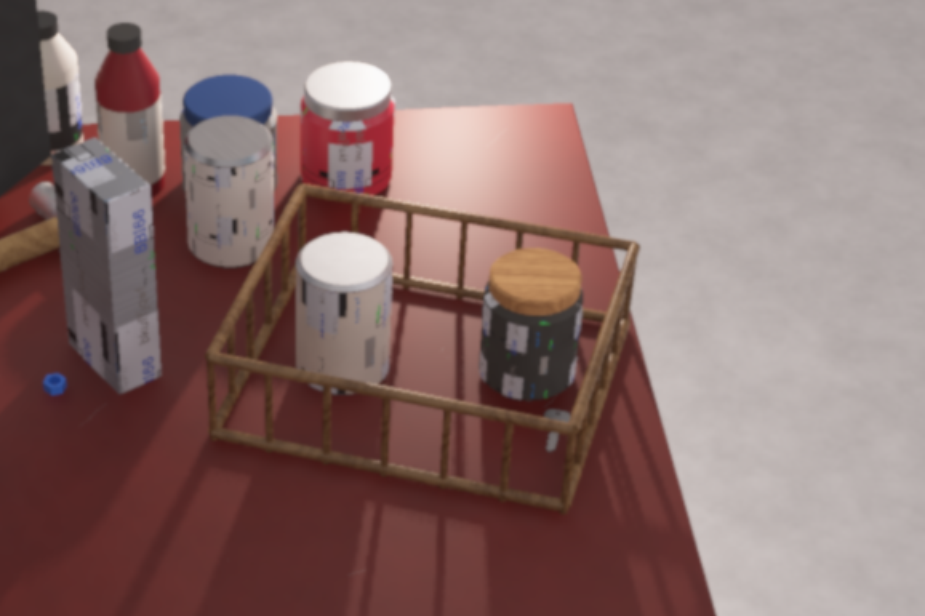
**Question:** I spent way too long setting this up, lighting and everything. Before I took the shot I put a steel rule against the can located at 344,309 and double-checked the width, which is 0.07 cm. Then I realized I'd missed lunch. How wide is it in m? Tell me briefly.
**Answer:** About 0.07 metres, going by the photo. Is 0.07 cm a typo?

